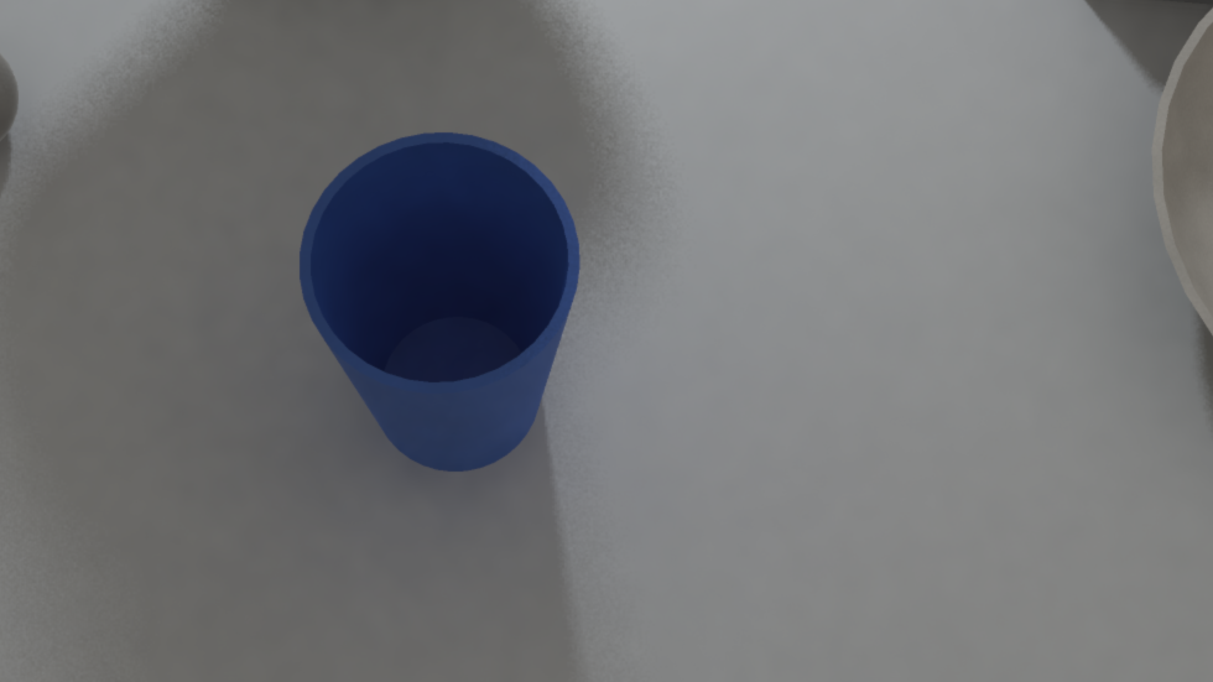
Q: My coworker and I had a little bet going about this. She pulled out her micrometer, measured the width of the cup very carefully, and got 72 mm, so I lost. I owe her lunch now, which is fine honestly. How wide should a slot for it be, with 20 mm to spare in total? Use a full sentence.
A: It works out to 92 mm.
